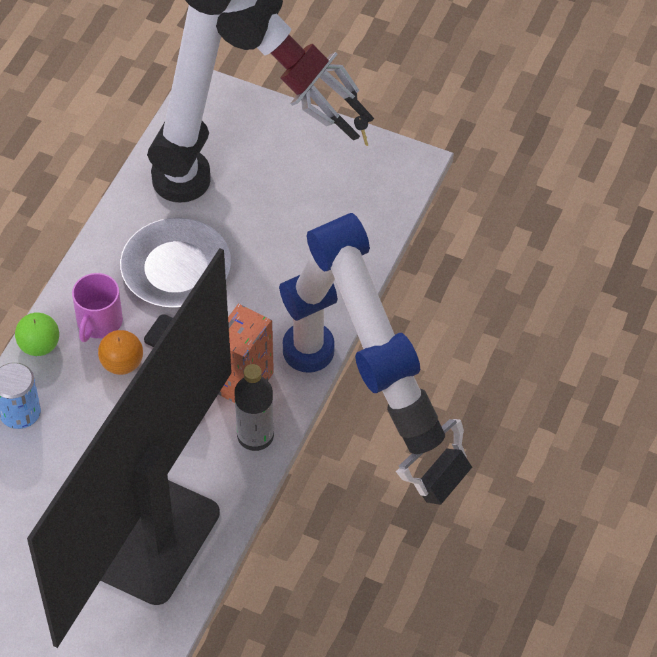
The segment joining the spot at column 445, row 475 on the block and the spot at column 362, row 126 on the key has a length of 2.2 ft.
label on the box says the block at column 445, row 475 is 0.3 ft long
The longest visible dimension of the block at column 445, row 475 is 0.3 ft.
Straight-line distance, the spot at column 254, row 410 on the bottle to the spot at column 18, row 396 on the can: 1.3 ft.
